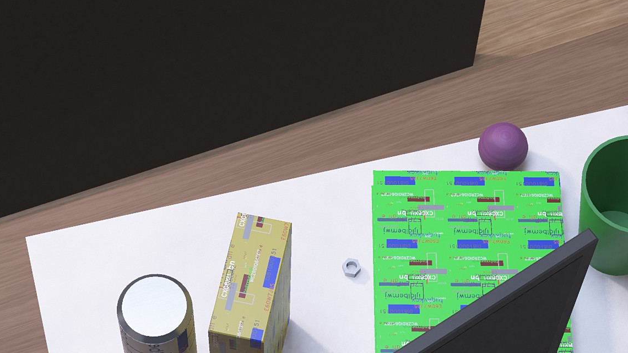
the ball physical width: 0.04 m.
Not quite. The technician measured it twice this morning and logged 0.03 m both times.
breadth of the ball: 0.03 m.
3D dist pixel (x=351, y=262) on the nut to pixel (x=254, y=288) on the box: 0.16 m.
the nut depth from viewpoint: 1.09 m.
